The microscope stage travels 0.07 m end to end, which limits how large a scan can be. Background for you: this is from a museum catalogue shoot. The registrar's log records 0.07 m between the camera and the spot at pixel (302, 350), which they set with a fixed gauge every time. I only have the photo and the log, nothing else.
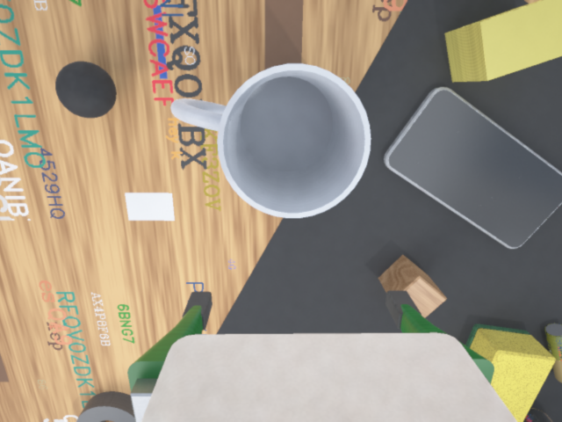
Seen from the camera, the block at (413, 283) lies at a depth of 0.26 m.
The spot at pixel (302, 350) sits 0.07 m from the camera.
